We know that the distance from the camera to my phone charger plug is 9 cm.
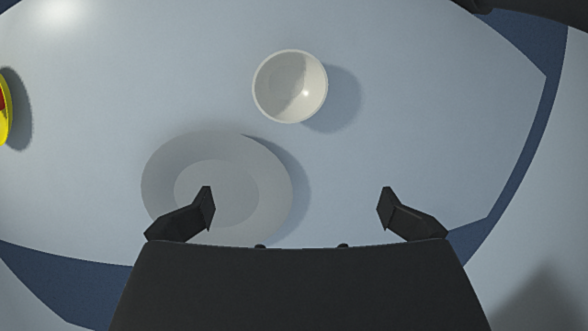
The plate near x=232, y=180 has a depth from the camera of 32.1 cm.
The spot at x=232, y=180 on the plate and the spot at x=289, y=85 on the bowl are 15.4 cm apart.
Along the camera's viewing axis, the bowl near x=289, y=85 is 26.7 cm out.
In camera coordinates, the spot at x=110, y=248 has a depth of 34.9 cm.
